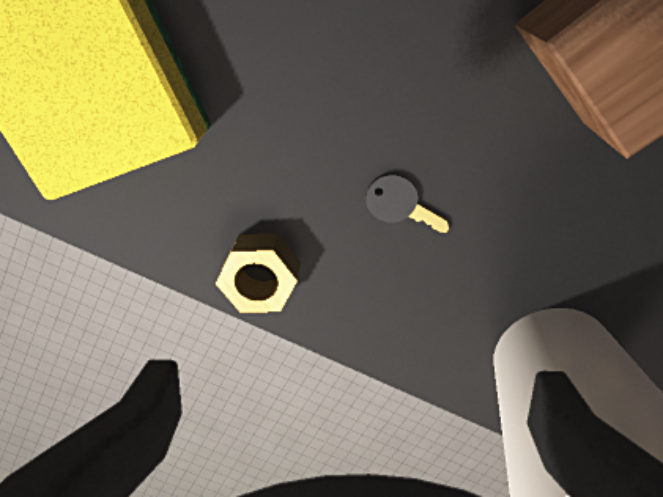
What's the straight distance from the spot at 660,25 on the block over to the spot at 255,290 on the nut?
about 0.195 m

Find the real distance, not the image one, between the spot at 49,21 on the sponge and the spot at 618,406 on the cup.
about 0.249 m

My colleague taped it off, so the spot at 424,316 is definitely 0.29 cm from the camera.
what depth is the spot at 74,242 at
about 0.28 m

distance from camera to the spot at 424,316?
About 0.29 m, going by the photo. Is 0.29 cm a typo?

